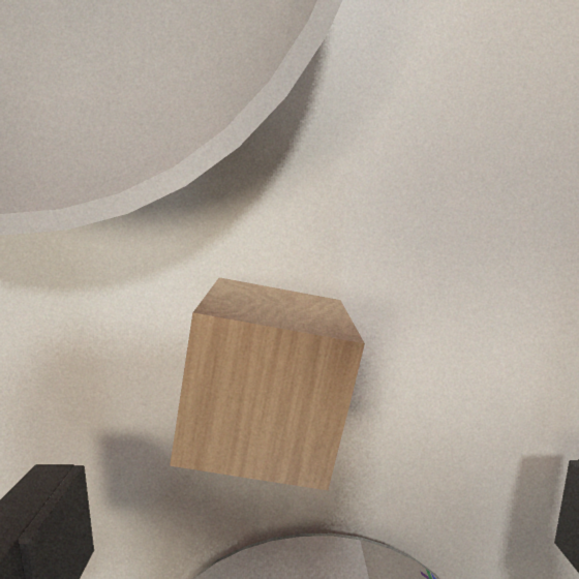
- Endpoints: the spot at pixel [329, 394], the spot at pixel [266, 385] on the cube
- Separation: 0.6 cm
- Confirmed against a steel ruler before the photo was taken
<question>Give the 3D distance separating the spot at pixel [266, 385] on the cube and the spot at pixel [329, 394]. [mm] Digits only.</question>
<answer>6</answer>
